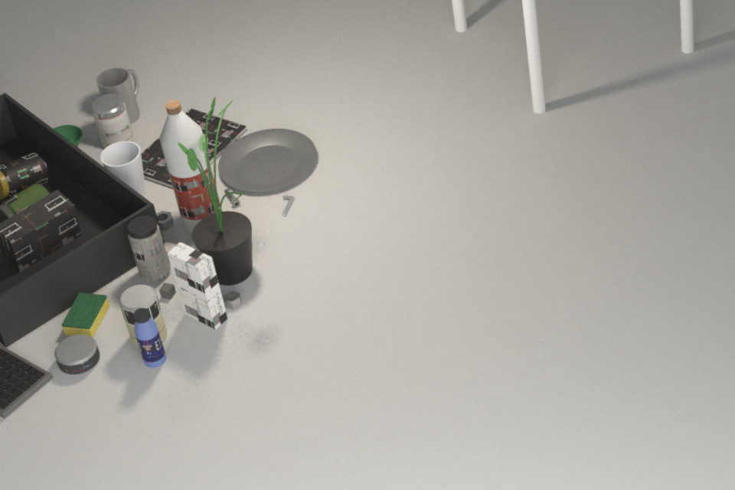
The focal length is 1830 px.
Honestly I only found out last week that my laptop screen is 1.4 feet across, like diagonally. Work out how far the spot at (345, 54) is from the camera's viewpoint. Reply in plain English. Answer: The camera sees the spot at (345, 54) at a depth of 14.1 feet.
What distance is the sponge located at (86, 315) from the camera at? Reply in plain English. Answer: The distance between the lens and the sponge located at (86, 315) is 12.1 feet.
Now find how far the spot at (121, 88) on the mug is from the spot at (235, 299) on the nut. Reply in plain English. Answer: As the crow flies, the spot at (235, 299) on the nut to the spot at (121, 88) on the mug is 2.3 feet.
